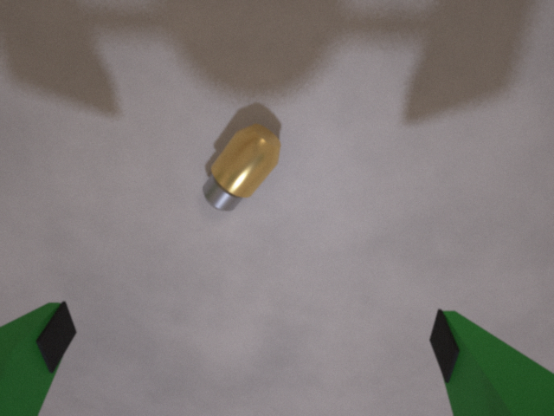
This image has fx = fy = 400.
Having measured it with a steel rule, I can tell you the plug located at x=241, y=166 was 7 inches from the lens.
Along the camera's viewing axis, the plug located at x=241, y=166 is 7 inches out.
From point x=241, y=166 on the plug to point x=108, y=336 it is 7 inches.
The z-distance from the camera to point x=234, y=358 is 11 inches.
